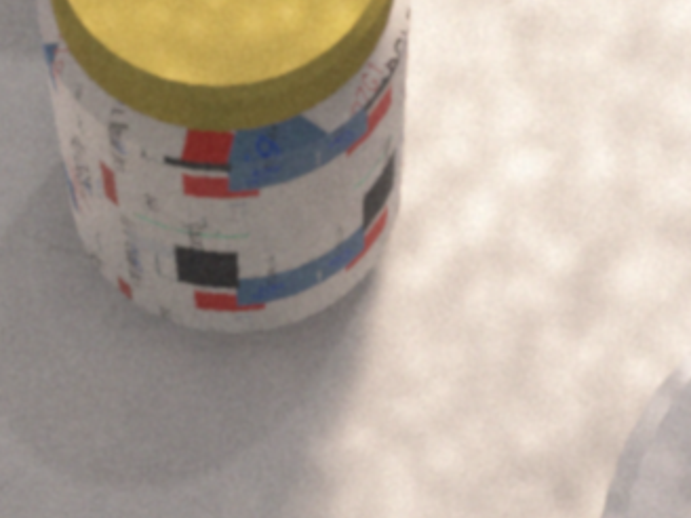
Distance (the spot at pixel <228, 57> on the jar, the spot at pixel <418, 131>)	11.3 cm
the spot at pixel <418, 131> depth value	62.9 cm
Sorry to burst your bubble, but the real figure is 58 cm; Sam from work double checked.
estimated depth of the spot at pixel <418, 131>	58 cm
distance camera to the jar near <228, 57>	48.1 cm
